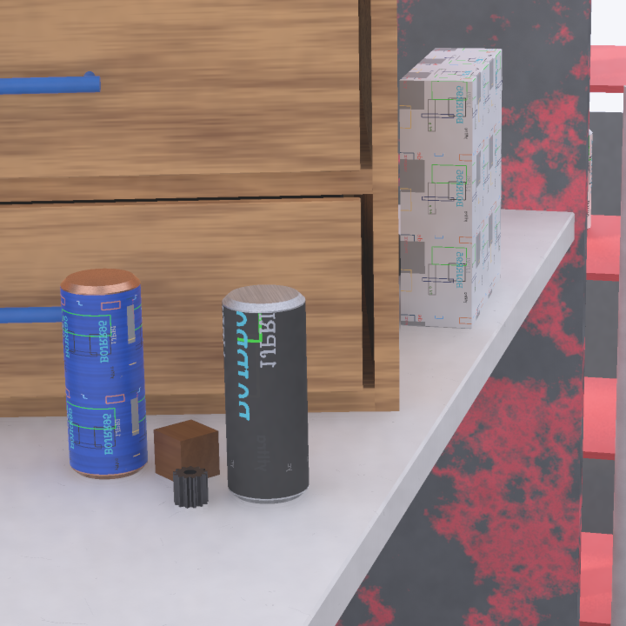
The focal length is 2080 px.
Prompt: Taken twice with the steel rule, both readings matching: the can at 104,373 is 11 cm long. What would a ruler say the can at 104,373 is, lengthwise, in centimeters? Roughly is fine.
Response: 11 cm

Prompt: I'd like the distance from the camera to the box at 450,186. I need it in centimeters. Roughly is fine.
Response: about 131 cm

